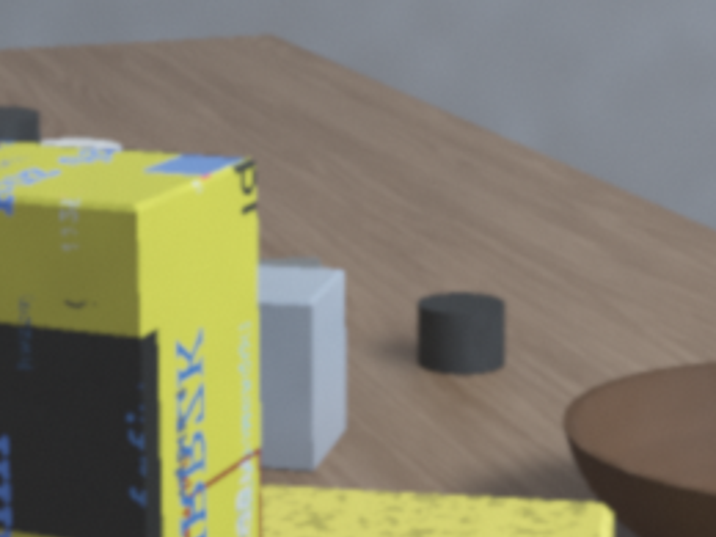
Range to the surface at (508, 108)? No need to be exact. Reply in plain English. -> It's roughly 397 cm from the lens.
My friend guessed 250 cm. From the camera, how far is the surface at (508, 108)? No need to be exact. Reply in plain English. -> Its depth is about 397 cm.
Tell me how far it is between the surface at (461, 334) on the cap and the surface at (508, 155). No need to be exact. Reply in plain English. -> That's roughly 43 cm.
